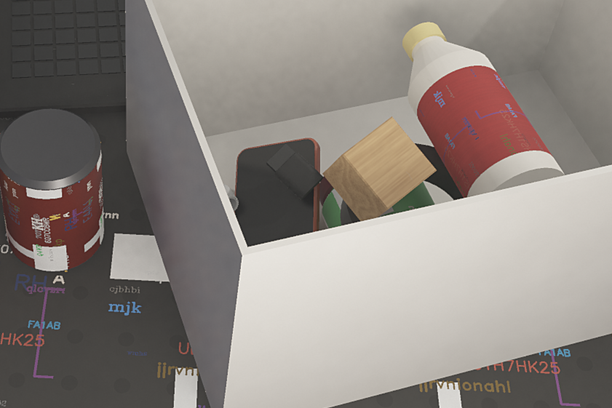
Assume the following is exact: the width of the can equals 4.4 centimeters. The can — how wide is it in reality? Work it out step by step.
Actual size = 4.4 cm (from the question)
There's nothing to calculate: the width is 4.4 cm.
